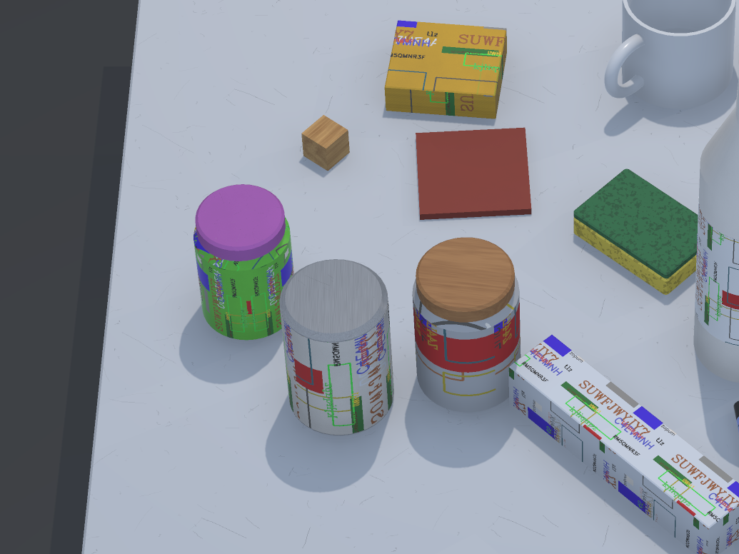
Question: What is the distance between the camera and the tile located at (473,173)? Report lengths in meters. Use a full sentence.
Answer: The depth of the tile located at (473,173) is 2.64m.

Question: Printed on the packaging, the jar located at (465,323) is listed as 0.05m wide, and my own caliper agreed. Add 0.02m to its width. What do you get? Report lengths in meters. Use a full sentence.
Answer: That would be 0.07m.

